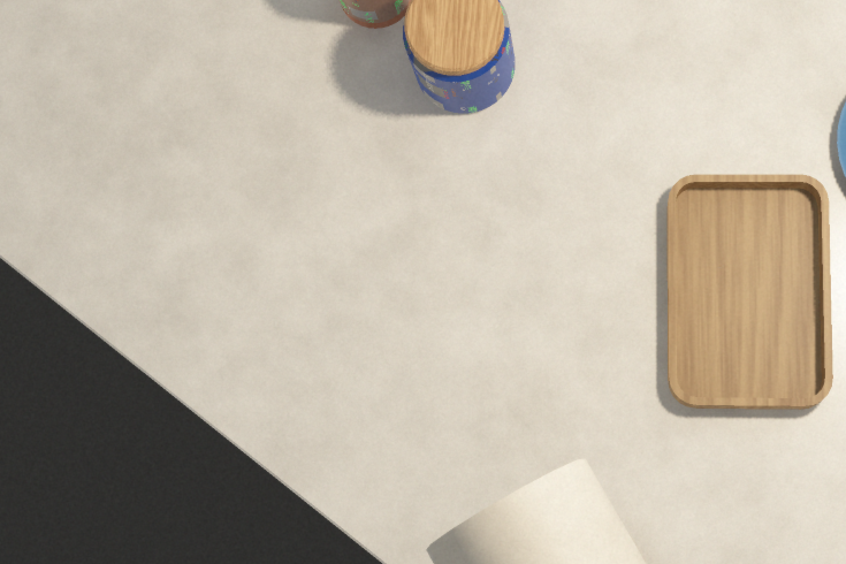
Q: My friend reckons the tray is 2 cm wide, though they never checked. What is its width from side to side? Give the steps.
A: Distance from the camera ≈ 143.8 cm
Edges: (668, 292), (830, 291)
Span in the image = √((830 - 668)² + (292 - 291)²) = 162 px
Focal length ≈ 1790 px
Real span = distance from the camera · span in the image / focal length = 143.8 · 162 / 1790 = 13.0 cm
